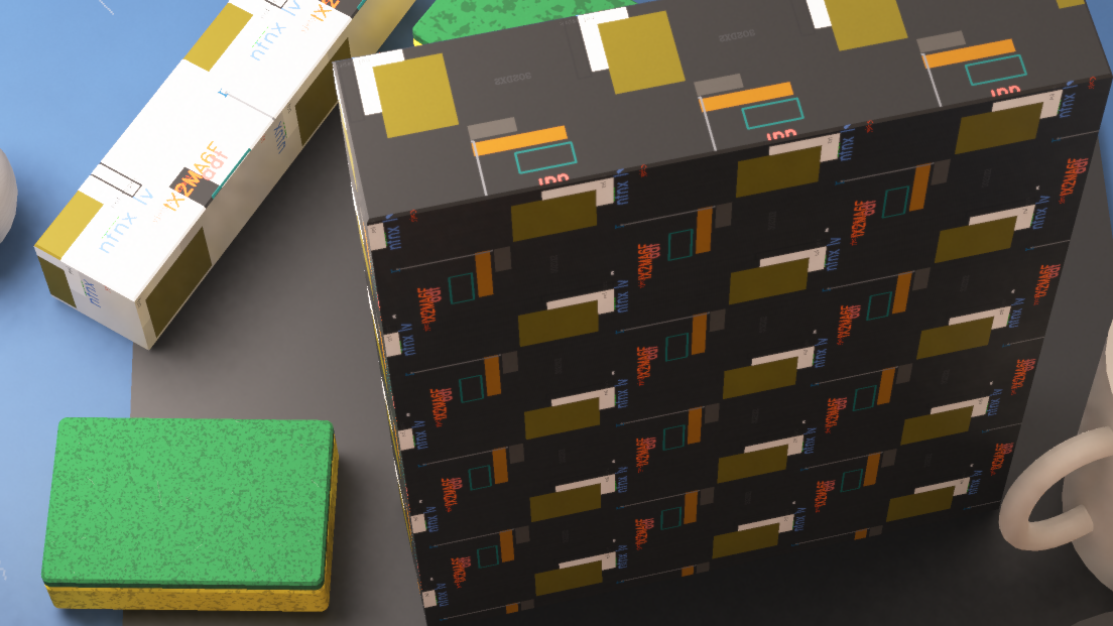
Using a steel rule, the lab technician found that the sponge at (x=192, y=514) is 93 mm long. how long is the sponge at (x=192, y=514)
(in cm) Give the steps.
Actual size ~ 9.3 cm, as given
No estimate is needed, so the answer is 9.3 cm.
